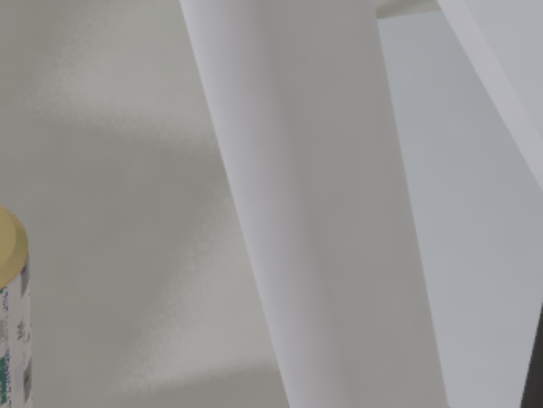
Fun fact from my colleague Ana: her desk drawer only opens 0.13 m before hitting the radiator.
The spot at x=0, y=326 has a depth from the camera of 0.74 m.
